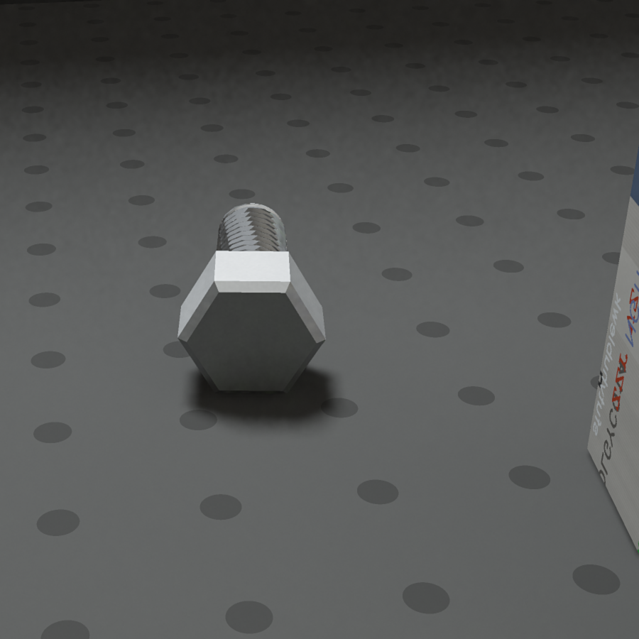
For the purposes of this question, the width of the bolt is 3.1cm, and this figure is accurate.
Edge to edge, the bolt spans 3.1cm.
